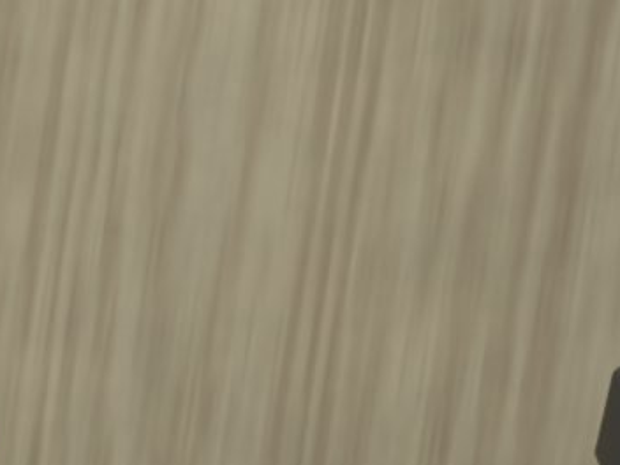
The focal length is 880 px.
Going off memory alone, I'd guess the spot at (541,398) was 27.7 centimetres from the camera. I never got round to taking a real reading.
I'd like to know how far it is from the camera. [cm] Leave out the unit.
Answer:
33.2
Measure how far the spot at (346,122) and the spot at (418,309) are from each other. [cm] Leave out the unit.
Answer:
7.6
